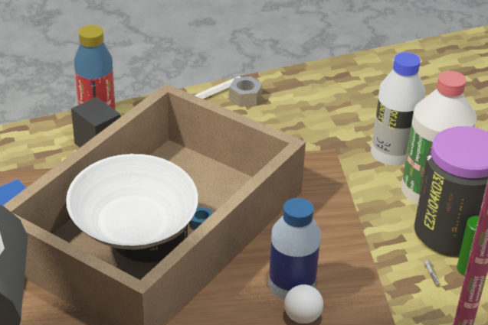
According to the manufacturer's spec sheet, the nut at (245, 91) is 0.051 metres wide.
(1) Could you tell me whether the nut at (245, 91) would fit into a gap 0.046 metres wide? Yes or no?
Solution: No
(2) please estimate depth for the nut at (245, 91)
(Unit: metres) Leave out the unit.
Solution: 1.65
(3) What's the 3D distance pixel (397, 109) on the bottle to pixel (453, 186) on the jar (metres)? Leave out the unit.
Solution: 0.202
